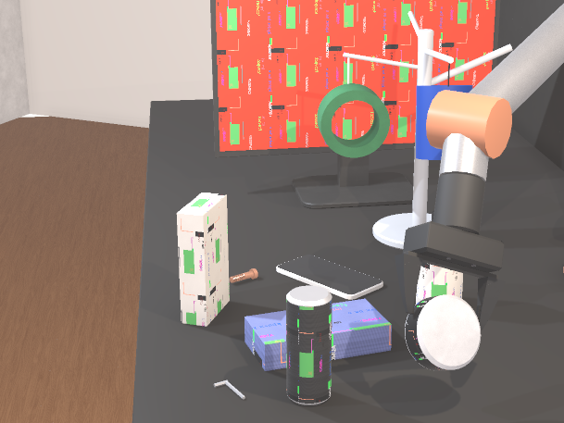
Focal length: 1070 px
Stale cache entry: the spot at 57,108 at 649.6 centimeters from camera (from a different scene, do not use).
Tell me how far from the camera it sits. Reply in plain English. I'd estimate 583.3 centimeters.
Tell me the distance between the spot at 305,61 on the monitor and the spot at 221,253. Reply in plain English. I get 54.5 centimeters.
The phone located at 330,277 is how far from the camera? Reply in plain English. I'd estimate 160.3 centimeters.
